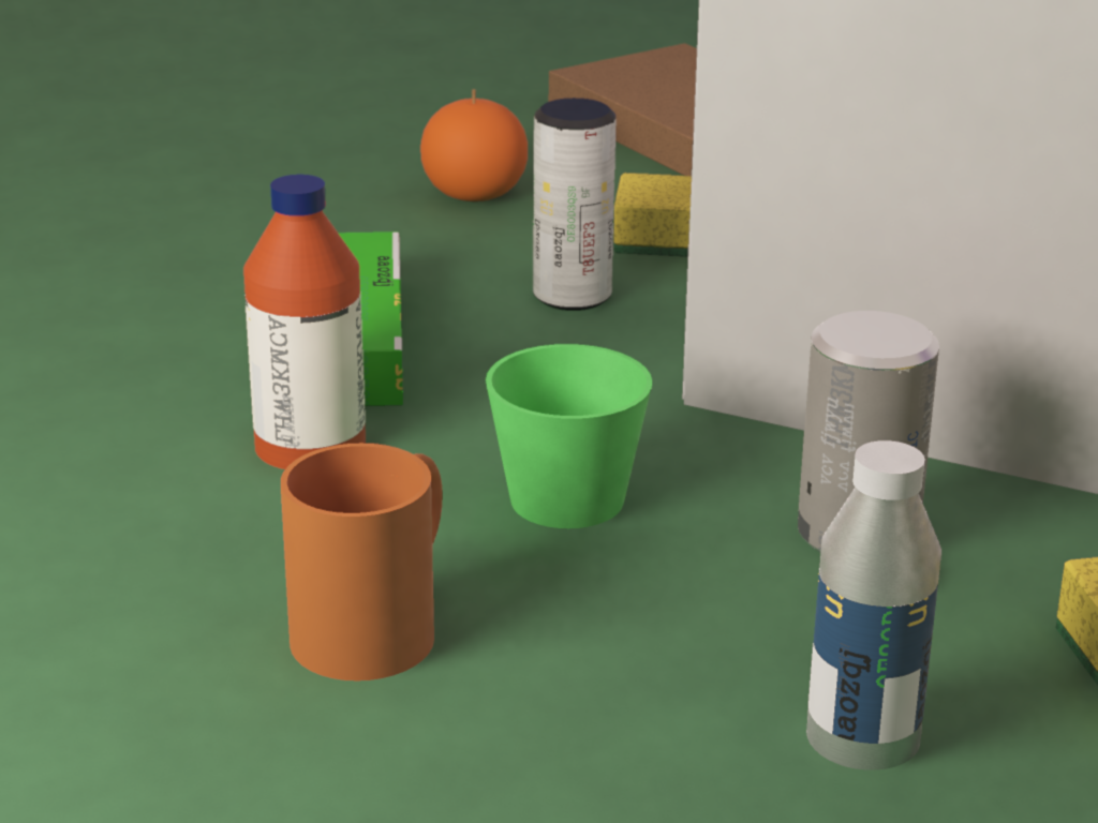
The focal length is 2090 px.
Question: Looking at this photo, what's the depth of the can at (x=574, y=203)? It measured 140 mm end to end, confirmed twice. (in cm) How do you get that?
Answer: Actual span = 14.0 cm, as given
Endpoints: (573, 310), (575, 98)
Span in the image = sqrt((575 - 573)^2 + (310 - 98)^2) = 212 px
Distance from the camera = focal length * actual span / span in the image = 2090 * 14.0 / 212 = 138.0 cm
